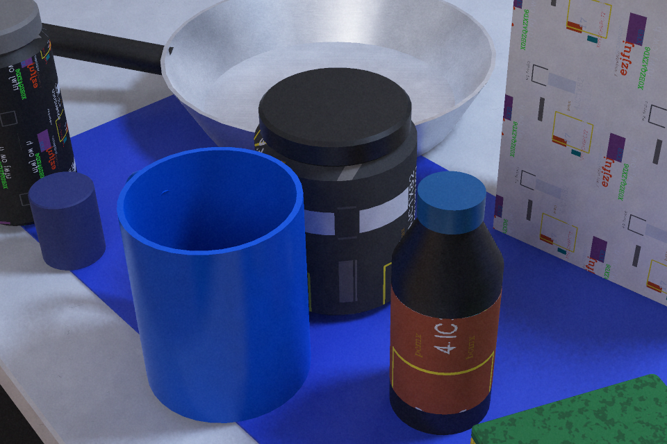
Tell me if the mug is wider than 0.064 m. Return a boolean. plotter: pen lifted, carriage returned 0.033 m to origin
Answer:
True
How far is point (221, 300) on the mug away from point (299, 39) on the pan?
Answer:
0.412 m
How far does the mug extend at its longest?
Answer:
0.138 m
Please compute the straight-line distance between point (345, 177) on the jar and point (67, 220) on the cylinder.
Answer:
0.178 m
